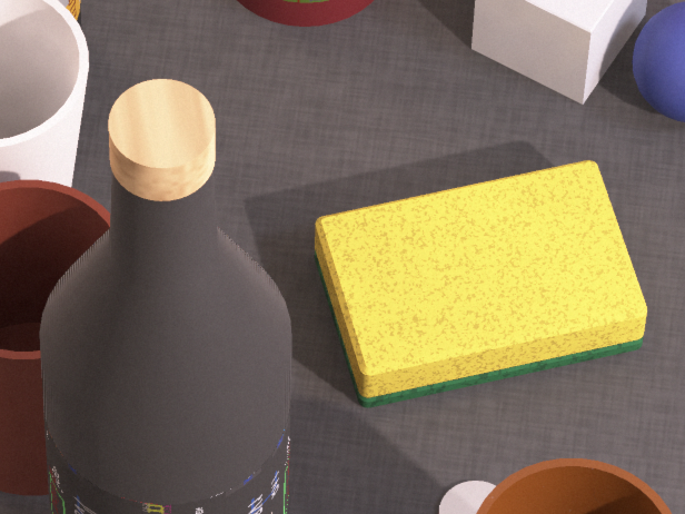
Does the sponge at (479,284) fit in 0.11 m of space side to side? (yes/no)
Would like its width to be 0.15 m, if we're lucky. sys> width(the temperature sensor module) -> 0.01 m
Yes
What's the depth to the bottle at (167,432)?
1.43 m
